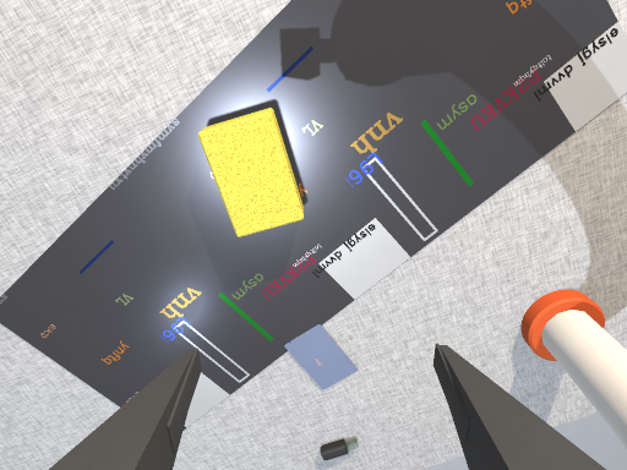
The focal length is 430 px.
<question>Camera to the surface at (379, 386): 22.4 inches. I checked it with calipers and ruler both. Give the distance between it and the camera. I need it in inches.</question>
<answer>22.4 inches</answer>
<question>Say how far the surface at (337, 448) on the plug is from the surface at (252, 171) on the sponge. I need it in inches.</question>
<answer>approximately 15.9 inches</answer>
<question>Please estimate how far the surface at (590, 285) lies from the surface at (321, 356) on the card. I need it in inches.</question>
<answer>approximately 13.3 inches</answer>
